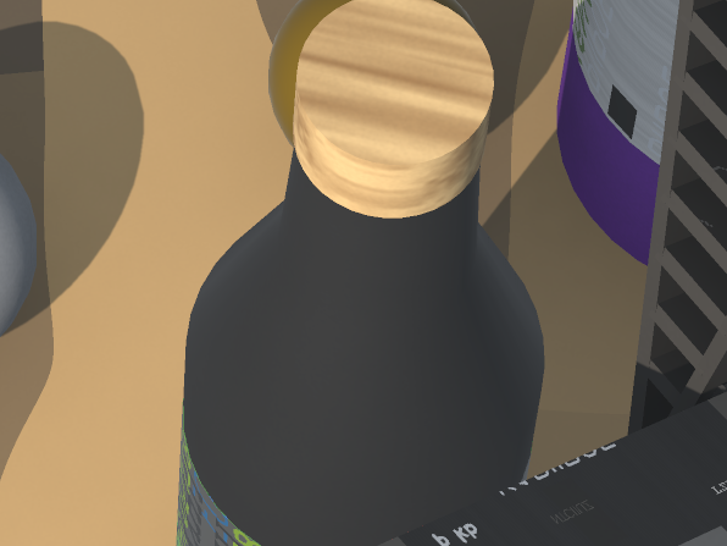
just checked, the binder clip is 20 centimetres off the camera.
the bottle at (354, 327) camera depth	88.8 centimetres.
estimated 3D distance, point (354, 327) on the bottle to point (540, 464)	19.3 centimetres.
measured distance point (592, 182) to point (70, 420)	11.2 centimetres.
